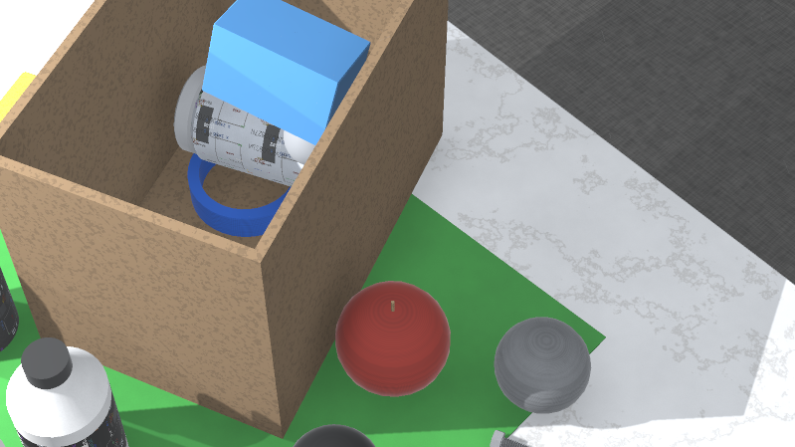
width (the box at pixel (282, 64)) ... 9.9 centimetres.
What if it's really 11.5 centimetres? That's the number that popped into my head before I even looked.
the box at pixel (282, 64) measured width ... 9.9 centimetres.
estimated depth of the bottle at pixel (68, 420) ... 90 centimetres.
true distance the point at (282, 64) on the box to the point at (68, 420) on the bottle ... 26.9 centimetres.
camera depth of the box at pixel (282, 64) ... 94.6 centimetres.
